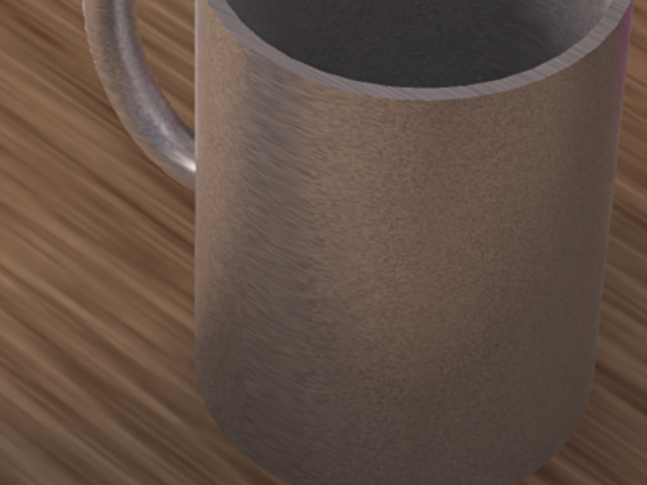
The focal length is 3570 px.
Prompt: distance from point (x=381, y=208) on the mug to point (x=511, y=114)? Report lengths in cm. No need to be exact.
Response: 3 cm.

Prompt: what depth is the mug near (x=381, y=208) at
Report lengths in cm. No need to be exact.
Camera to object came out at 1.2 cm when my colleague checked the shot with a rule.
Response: That 1.2 cm doesn't fit this picture. I'd estimate 60 cm.

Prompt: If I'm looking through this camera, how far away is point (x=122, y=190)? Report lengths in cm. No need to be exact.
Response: 71 cm.

